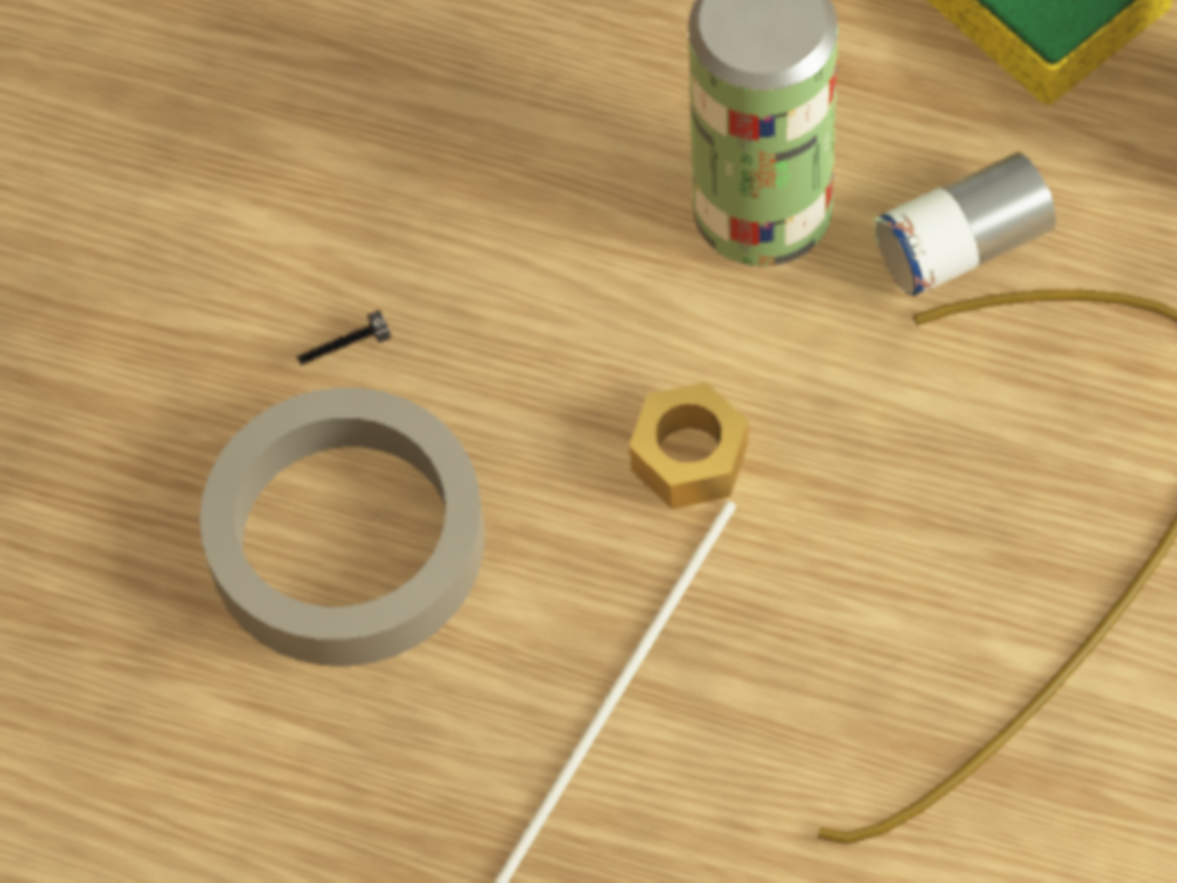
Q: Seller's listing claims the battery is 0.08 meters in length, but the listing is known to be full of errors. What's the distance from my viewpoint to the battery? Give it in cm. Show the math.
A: Physical size ≈ 6.5 cm
Edge pixels: (886, 260), (1045, 186)
Size in the image = √((1045 − 886)² + (260 − 186)²) = 175 px
Focal length ≈ 3930 px
Depth = focal length × physical size ÷ size in the image = 3930 × 6.5 ÷ 175 = 146.0 cm
